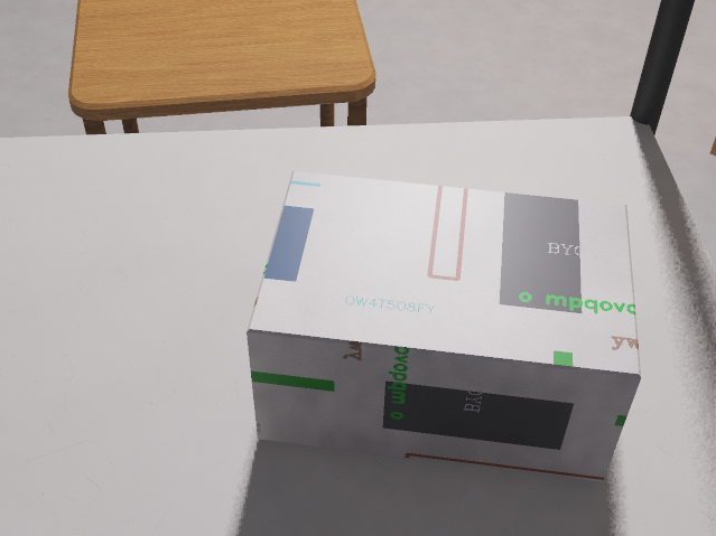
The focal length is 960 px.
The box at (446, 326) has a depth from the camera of 30cm.
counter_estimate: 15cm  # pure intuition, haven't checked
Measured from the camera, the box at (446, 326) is 30cm away.
